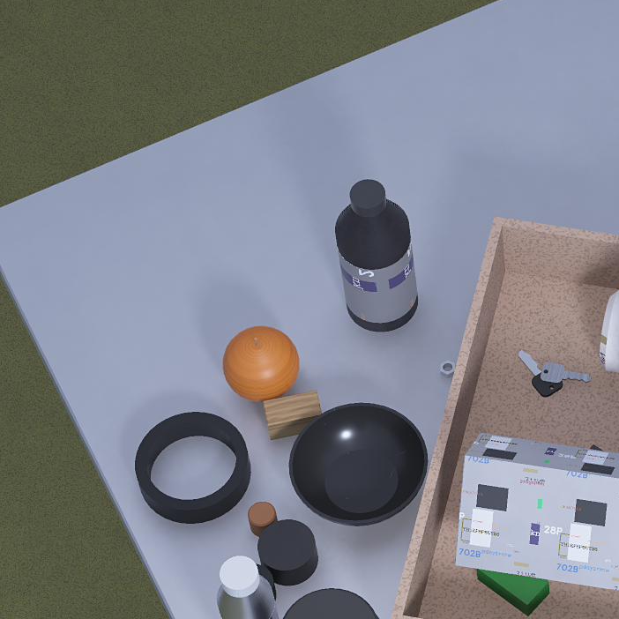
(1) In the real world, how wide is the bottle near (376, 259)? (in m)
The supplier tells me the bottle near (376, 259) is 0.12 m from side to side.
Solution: No need to estimate: it's 0.12 m.
